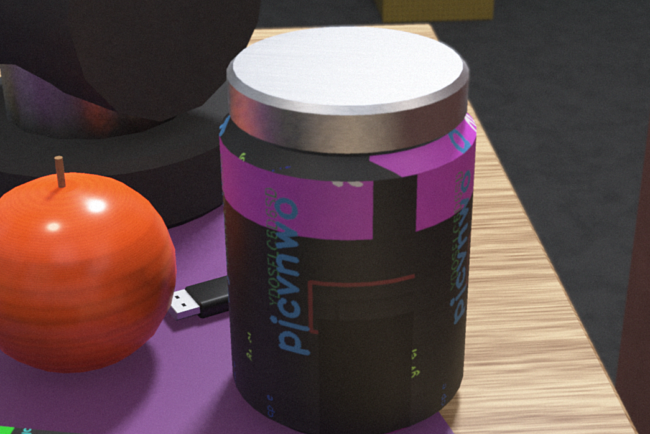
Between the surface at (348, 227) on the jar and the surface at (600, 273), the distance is 185 centimeters.
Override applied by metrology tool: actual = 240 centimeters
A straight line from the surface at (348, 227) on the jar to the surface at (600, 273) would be 240 centimeters long.
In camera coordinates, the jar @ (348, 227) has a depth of 41 centimeters.
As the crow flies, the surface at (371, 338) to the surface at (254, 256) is 5 centimeters.
